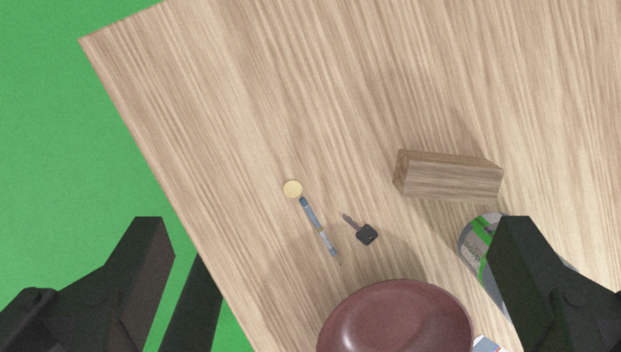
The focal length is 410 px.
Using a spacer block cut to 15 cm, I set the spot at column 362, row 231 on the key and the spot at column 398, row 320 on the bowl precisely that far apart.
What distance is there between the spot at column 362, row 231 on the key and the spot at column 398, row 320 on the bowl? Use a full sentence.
Taking depth into account, the spot at column 362, row 231 on the key and the spot at column 398, row 320 on the bowl are 15 cm apart.

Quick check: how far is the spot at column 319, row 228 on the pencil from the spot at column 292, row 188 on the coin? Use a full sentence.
A straight line from the spot at column 319, row 228 on the pencil to the spot at column 292, row 188 on the coin would be 6 cm long.

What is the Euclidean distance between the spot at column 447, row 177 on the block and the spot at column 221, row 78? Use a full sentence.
A string stretched from the spot at column 447, row 177 on the block to the spot at column 221, row 78 would measure 27 cm.

